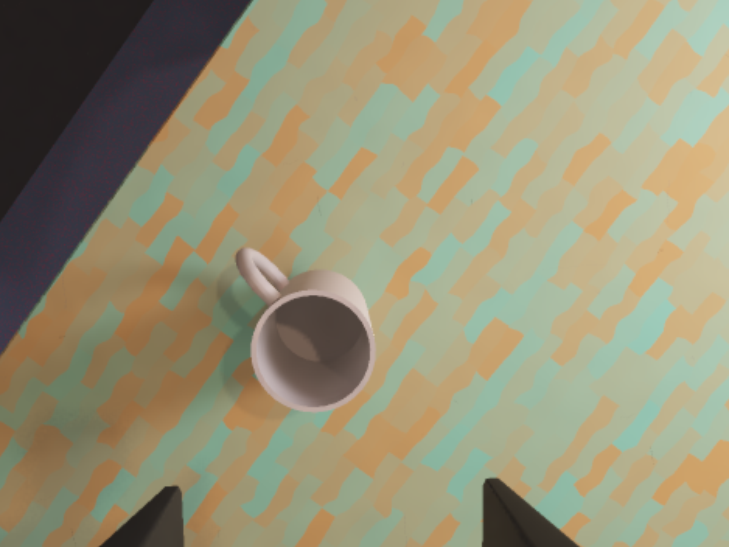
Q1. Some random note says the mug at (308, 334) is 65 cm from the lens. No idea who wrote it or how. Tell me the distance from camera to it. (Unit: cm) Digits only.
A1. 47.7

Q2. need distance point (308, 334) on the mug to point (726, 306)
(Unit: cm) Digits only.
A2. 30.2

